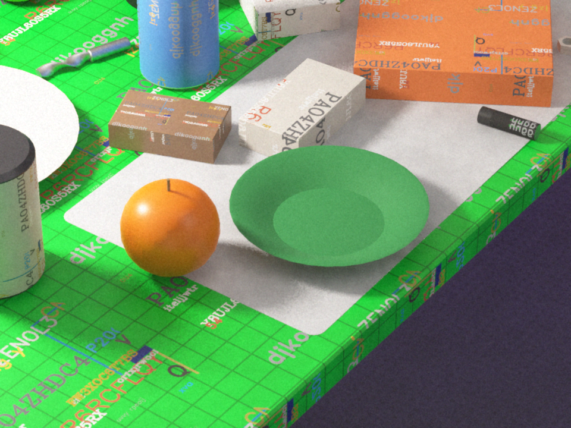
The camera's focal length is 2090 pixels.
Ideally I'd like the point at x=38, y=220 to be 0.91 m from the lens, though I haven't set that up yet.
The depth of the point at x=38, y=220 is 1.49 m.
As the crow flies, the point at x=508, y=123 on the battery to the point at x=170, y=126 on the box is 0.27 m.
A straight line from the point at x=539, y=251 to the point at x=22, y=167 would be 1.41 m long.
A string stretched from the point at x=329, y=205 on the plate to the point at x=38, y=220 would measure 0.23 m.
